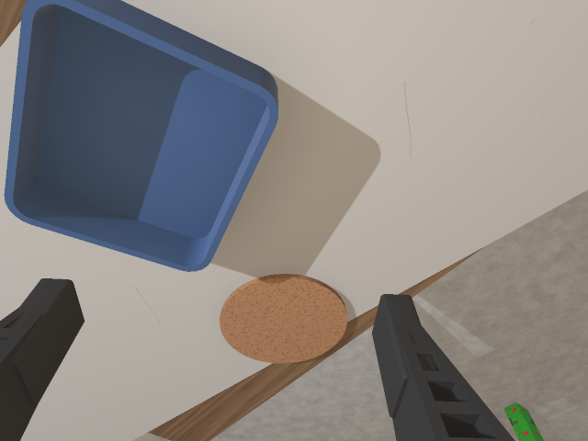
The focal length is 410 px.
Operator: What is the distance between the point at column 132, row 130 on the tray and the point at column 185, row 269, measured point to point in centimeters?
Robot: roughly 8.2 cm
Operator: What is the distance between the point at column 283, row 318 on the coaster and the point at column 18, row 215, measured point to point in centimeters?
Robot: roughly 17.9 cm
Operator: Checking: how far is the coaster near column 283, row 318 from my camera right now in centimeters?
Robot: roughly 30.4 cm
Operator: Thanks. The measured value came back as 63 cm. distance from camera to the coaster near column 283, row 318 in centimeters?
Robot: 63 cm
